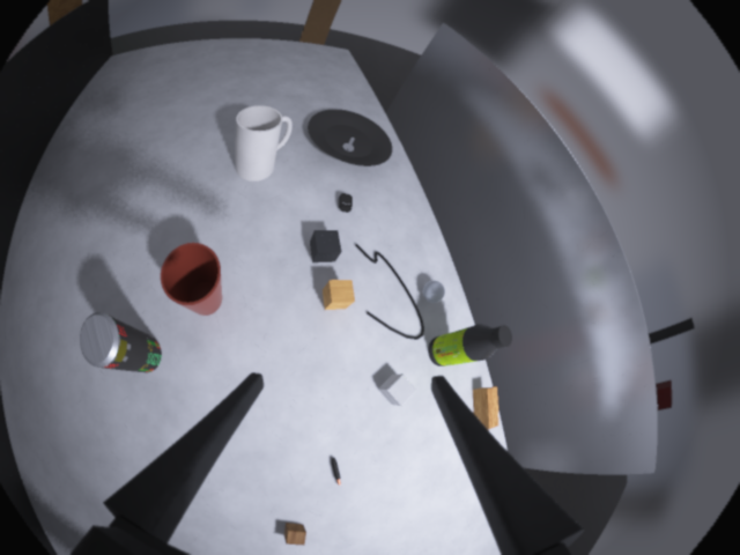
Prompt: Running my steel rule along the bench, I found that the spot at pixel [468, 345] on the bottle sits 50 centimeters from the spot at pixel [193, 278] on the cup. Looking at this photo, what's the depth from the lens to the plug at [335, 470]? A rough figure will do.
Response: ~38 centimeters

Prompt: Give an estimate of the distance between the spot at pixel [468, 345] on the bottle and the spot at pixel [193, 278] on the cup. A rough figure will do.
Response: 50 centimeters

